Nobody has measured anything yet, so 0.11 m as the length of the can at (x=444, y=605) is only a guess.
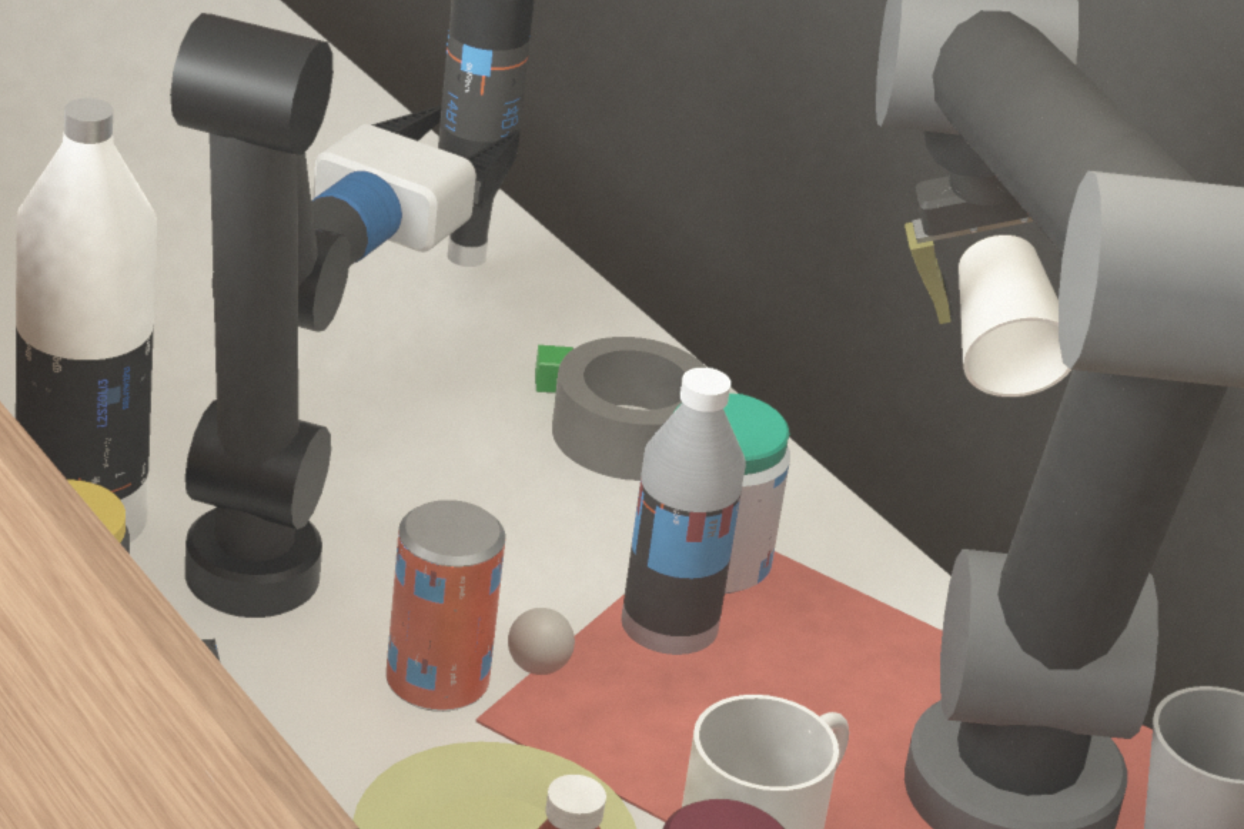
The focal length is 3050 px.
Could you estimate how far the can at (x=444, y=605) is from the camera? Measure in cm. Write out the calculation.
Physical size ≈ 13.4 cm
Edges: (434, 711), (455, 501)
Size in pixels = √((455 − 434)² + (711 − 501)²) = 211 px
Distance from the camera = focal length × physical size ÷ size in pixels = 3050 × 13.4 ÷ 211 = 193.7 cm
